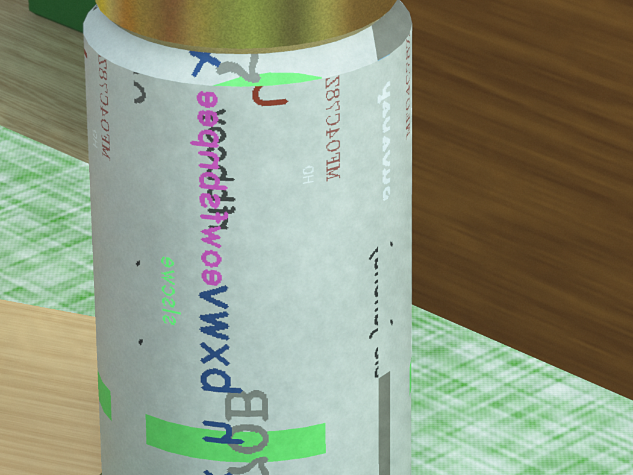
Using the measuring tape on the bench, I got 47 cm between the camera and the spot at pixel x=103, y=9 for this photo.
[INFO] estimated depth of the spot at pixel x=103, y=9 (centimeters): 47
